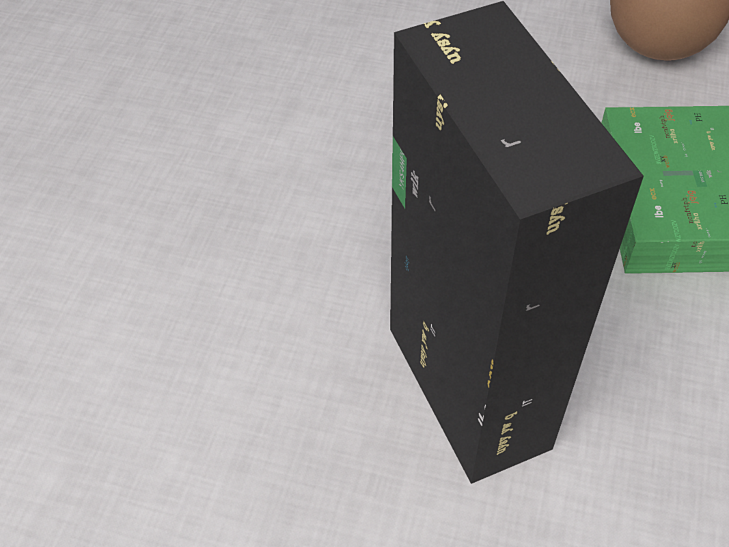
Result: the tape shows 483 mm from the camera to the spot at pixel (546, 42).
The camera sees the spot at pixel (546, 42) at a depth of 483 mm.
